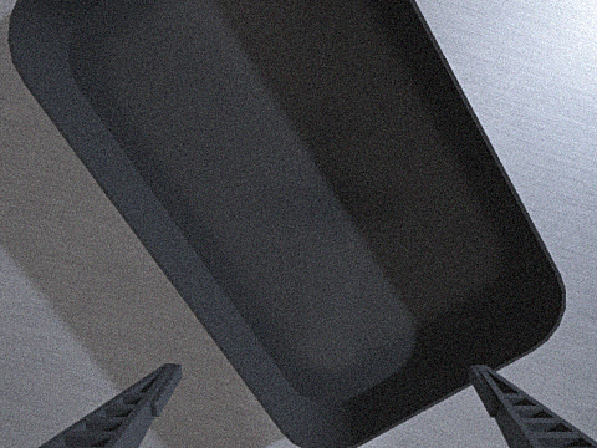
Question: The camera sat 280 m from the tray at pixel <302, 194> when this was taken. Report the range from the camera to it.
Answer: 280 m can't be right. It looks like about 280 millimetres.

